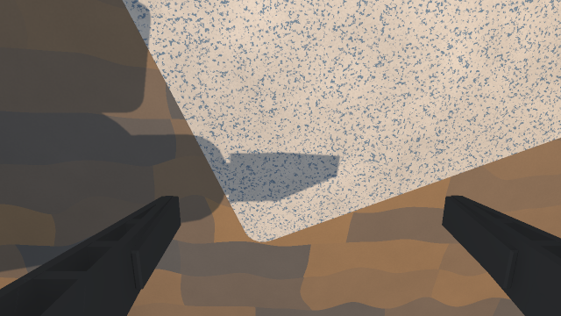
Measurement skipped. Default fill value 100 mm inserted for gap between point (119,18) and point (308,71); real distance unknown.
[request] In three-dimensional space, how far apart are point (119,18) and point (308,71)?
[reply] 77 mm
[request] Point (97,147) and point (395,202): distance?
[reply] 146 mm
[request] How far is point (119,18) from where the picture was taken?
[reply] 136 mm
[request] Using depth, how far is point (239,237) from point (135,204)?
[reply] 54 mm
